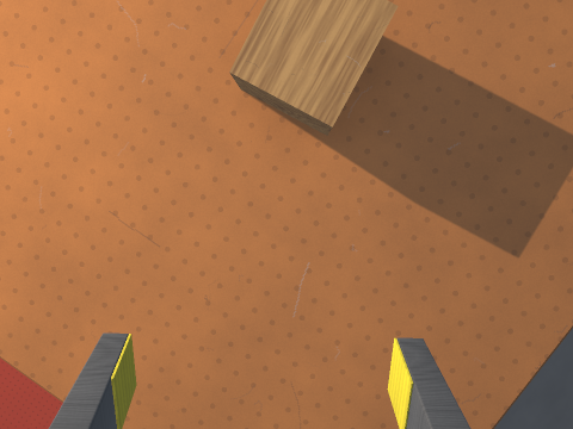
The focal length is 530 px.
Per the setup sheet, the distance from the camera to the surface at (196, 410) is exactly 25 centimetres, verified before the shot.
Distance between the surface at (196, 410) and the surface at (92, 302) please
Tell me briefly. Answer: Straight line: 7.2 centimetres.
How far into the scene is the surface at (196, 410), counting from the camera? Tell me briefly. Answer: It's 25 centimetres.
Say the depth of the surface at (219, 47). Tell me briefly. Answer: 23.9 centimetres from the camera.
